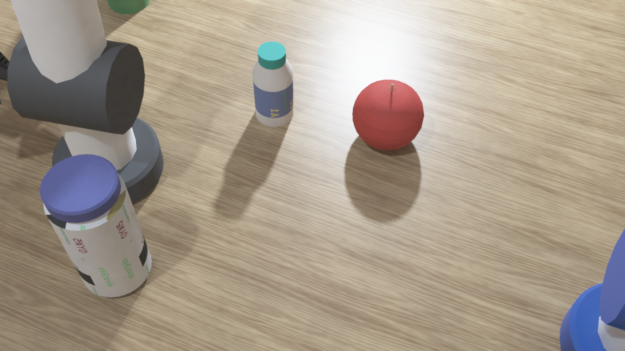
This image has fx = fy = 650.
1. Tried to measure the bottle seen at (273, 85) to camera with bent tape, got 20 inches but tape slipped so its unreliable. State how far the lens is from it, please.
Approximately 27.6 inches.
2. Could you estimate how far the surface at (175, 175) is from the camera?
Close to 28 inches.
